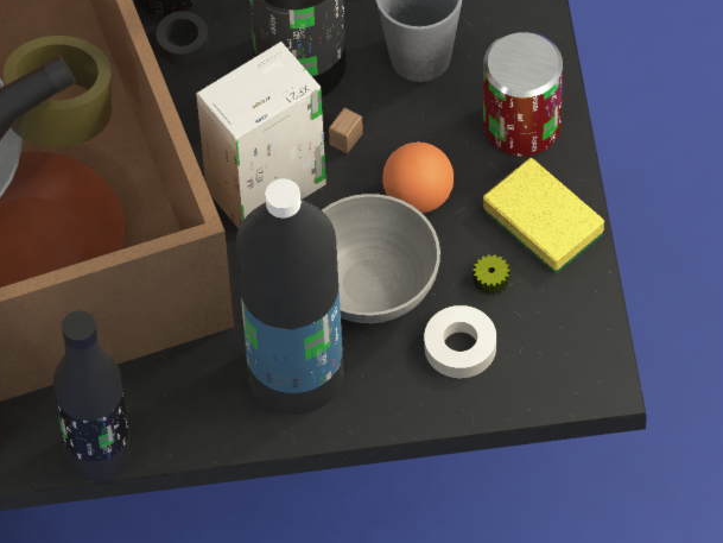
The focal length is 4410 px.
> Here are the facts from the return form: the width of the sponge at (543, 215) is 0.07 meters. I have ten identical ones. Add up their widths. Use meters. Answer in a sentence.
Going by the figure you gave, it's 0.7 meters.
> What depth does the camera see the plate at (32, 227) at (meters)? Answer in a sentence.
Relative to the camera, the plate at (32, 227) sits at a depth of 4.1 meters.
